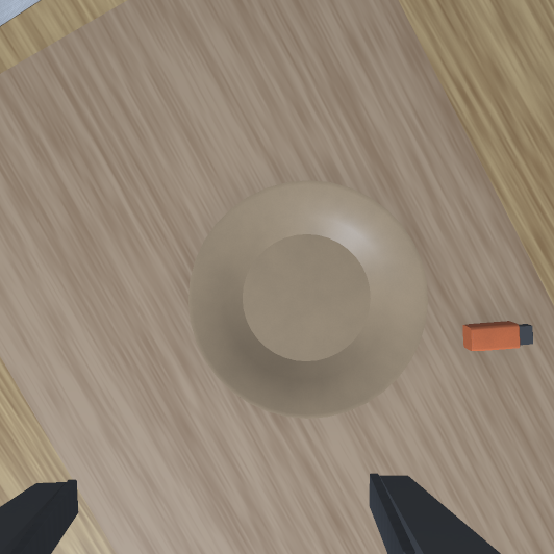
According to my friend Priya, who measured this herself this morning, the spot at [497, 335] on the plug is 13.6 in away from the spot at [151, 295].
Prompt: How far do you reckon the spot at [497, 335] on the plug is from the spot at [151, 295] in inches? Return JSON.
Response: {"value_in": 13.6}

